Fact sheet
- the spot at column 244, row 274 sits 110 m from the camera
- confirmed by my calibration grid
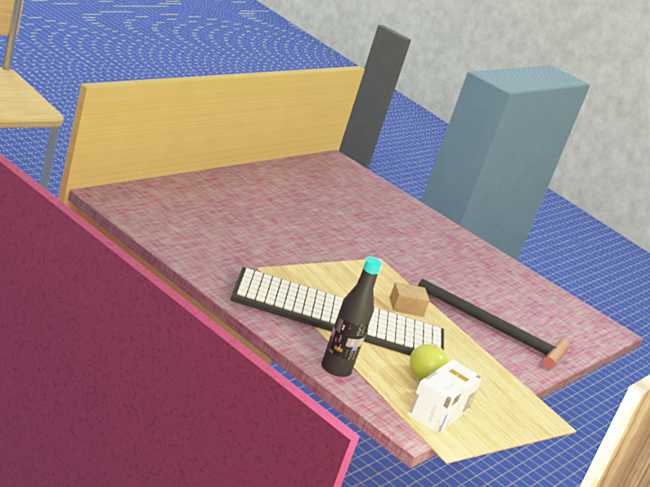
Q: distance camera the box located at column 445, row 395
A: 1.93 m
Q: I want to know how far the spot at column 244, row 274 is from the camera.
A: It looks closer to 2.23 m, so I'd double-check that 110 m.
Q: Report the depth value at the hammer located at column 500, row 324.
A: 2.35 m
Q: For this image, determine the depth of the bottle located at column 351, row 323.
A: 1.98 m
